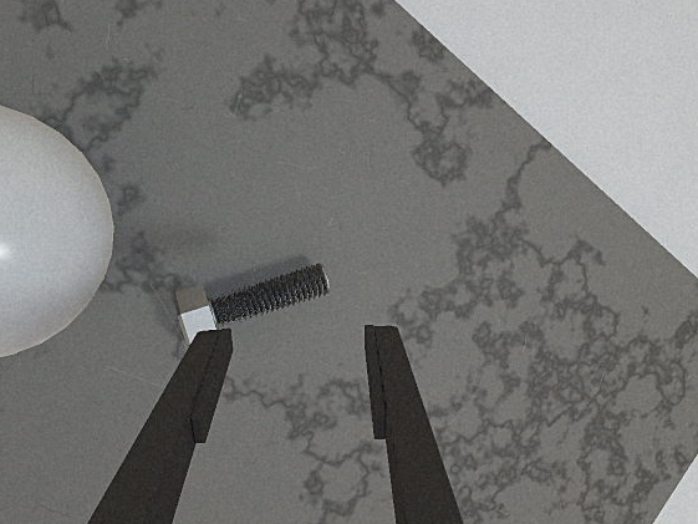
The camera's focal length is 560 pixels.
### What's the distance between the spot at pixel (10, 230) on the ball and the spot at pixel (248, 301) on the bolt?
about 3.2 inches

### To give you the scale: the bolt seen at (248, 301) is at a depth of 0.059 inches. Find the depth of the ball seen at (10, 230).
about 4.7 inches

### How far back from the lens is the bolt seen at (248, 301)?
I think there's been a mix-up: it looks like 7.3 inches, not 0.059 inches.

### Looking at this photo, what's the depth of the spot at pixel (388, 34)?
about 7.9 inches

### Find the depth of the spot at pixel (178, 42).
about 7.1 inches

